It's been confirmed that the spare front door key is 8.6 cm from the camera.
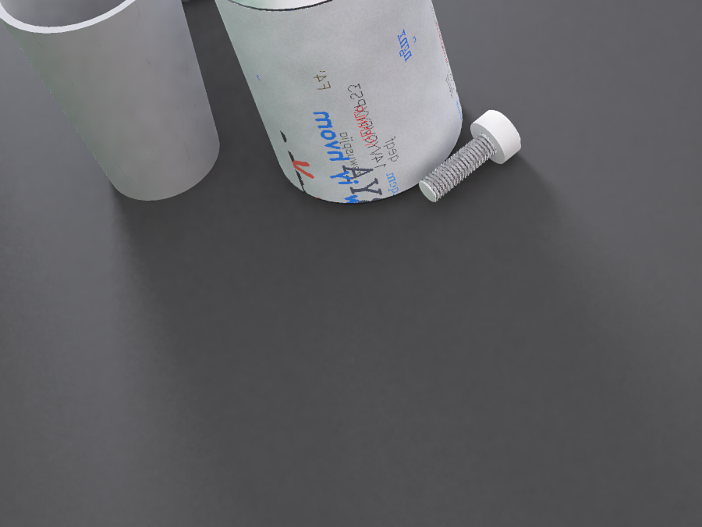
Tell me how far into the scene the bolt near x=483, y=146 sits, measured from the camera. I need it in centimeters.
around 72.2 cm

